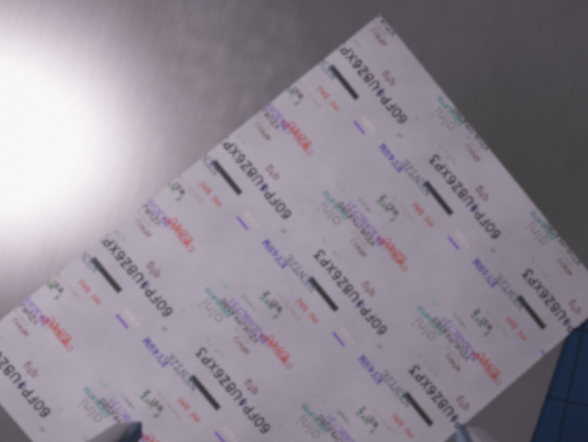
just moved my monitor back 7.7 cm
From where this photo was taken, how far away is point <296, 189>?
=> I'd estimate 28.7 cm.
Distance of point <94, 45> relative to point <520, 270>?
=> It's about 27 cm.
